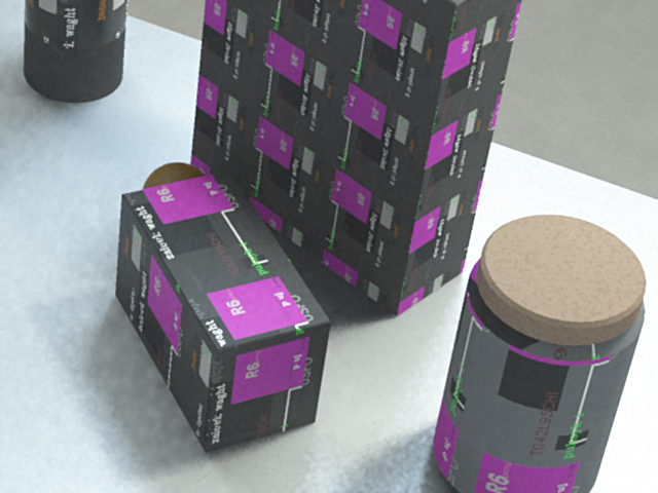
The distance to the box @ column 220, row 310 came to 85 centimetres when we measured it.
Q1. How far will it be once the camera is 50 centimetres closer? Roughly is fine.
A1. 35 centimetres

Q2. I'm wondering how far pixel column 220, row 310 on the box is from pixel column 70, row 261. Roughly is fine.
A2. Around 13 centimetres

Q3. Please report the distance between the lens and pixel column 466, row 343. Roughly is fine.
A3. Around 83 centimetres

